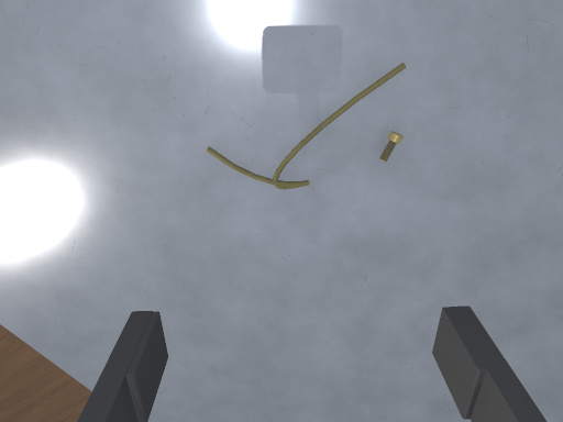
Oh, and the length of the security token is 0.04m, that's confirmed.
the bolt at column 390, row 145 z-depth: 0.35m
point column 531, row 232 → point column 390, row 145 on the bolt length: 0.19m
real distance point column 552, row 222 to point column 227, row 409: 0.45m
